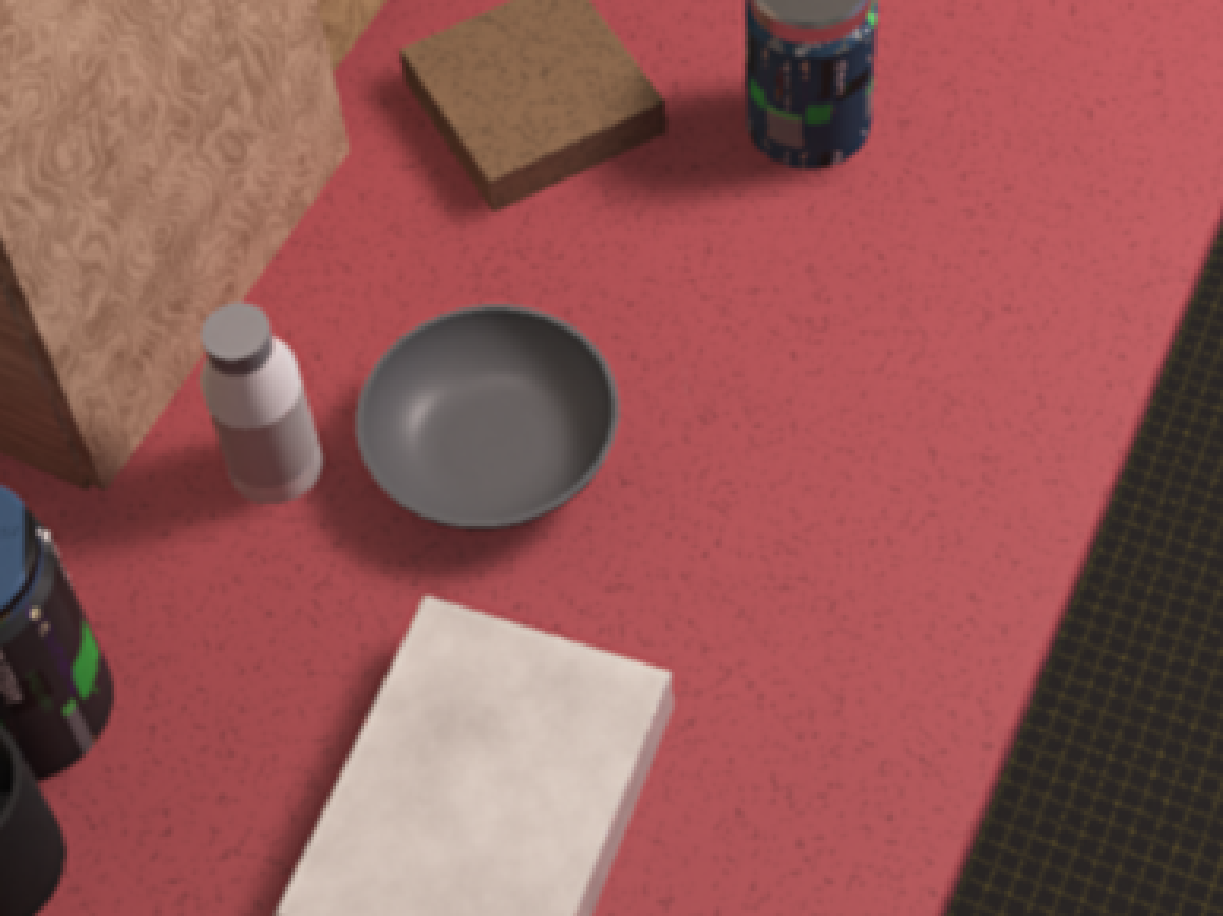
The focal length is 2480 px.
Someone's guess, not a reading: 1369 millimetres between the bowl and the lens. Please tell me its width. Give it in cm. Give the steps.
Distance: about 116.2 cm
Edge pixels: (359, 416), (616, 416)
Apparent size = 616 - 359 = 257 px
Real size = distance * apparent size / focal length = 116.2 * 257 / 2480 = 12.0 cm
